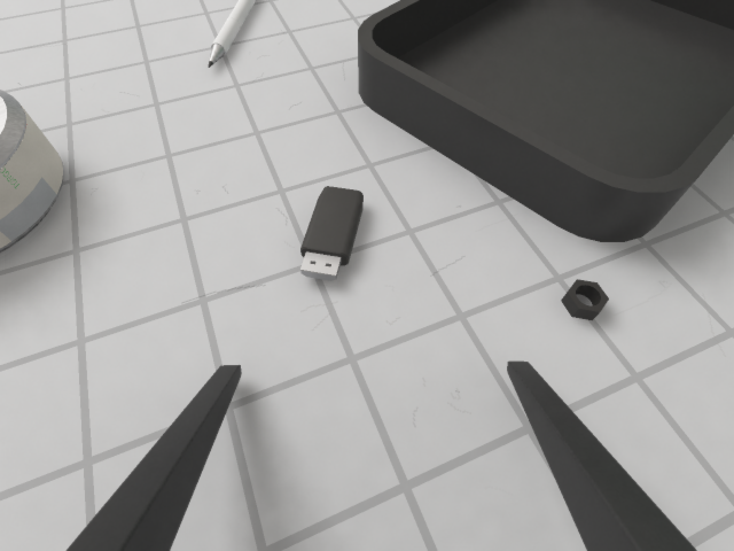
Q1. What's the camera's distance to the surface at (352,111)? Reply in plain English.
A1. It's about 0.226 m away.

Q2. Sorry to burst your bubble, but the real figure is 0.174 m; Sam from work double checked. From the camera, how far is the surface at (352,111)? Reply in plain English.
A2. I'll go with the given 0.174 m.

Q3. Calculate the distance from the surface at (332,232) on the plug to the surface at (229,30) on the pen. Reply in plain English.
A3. I get 0.131 m.

